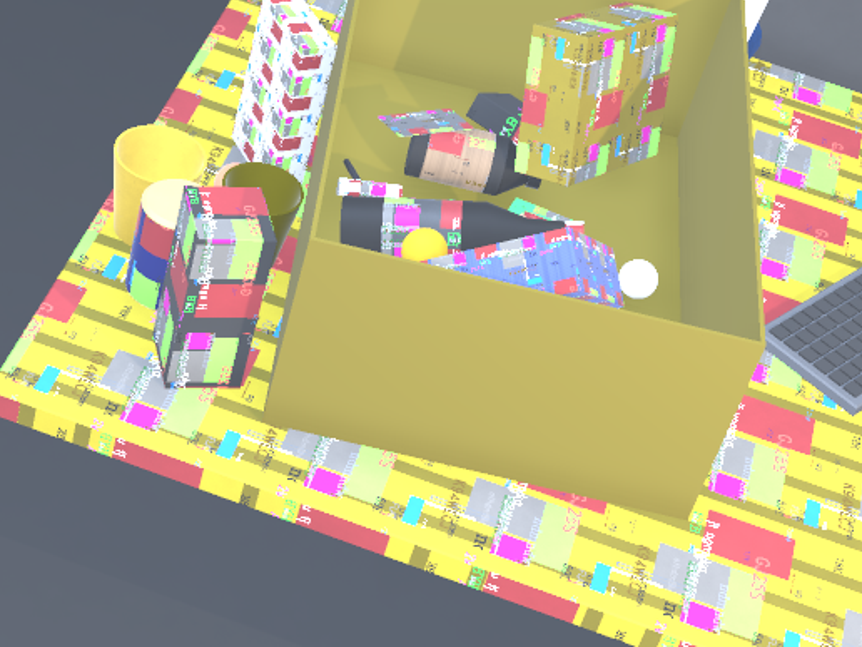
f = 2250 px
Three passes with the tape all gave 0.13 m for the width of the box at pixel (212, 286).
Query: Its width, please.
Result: 0.13 m.
